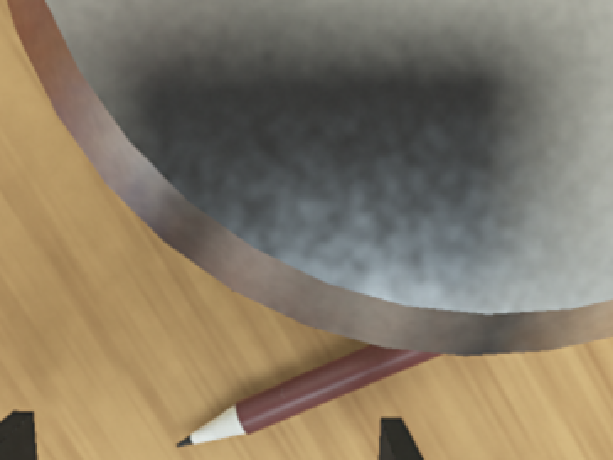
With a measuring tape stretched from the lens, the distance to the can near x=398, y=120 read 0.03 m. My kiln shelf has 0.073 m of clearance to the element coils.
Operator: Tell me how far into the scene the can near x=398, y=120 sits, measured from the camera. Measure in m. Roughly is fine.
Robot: 0.03 m
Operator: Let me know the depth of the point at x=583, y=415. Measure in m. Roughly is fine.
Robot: Roughly 0.15 m
